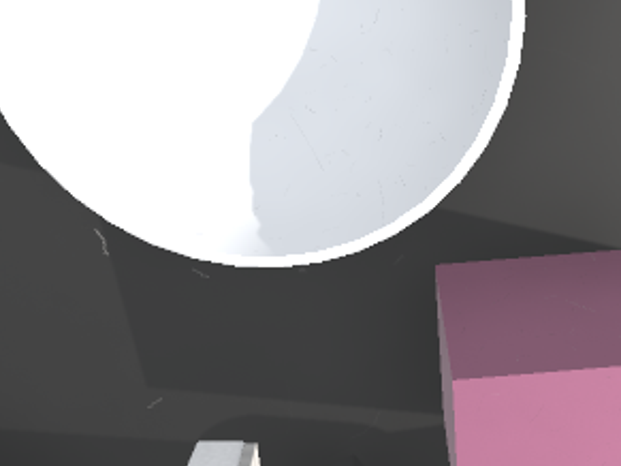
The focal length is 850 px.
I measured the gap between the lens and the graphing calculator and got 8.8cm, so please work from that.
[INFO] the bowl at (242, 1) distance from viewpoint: 22.3cm
